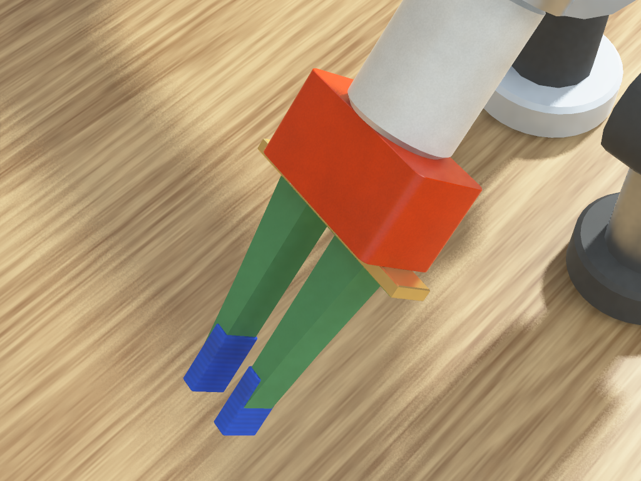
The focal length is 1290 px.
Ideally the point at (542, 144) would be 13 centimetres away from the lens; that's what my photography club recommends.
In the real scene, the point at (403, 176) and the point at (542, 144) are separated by 57.9 centimetres, point to point.
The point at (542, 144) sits 103.3 centimetres from the camera.
